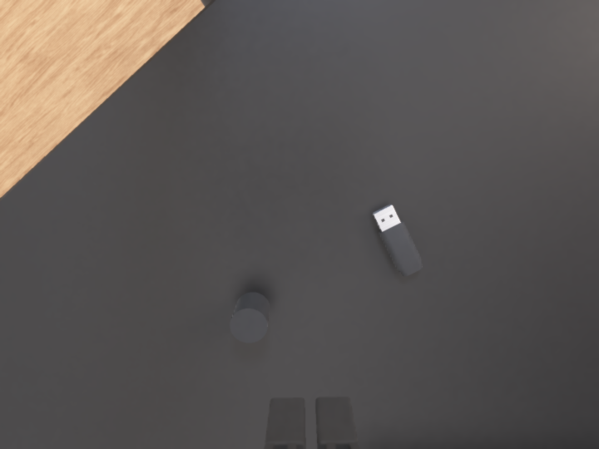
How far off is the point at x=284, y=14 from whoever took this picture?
7.8 in.

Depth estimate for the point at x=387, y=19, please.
7.8 in.

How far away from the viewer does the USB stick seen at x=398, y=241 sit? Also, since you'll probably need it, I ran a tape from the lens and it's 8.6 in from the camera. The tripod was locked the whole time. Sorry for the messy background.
8.6 in.

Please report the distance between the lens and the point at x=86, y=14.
40.3 in.

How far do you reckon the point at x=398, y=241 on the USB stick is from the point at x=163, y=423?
7.8 in.

